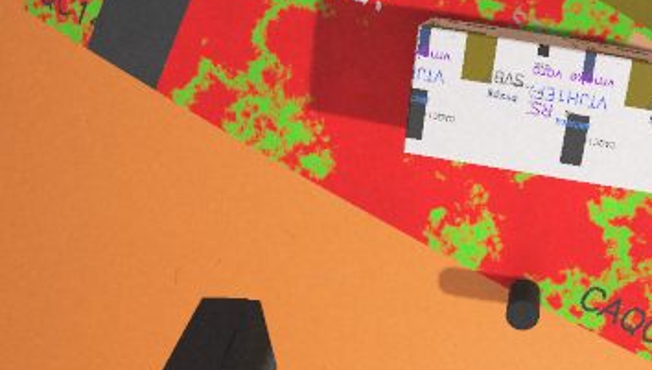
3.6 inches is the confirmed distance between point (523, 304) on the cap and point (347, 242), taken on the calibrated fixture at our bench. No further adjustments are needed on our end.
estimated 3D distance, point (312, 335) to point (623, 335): 6.3 inches.
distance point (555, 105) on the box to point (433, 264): 4.3 inches.
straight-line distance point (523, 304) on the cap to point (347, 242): 3.6 inches.
